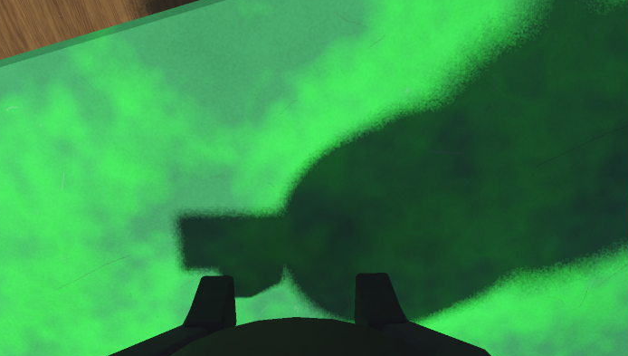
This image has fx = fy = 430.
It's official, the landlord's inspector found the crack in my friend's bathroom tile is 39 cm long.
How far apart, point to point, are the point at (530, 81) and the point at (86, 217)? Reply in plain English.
The point at (530, 81) and the point at (86, 217) are 13.6 cm apart.

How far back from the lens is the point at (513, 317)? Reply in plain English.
The camera sees the point at (513, 317) at a depth of 15 cm.

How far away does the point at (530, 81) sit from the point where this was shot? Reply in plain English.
The point at (530, 81) sits 12.3 cm from the camera.

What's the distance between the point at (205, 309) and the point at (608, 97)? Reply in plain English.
Going straight from the point at (205, 309) to the point at (608, 97) covers 12.6 cm.

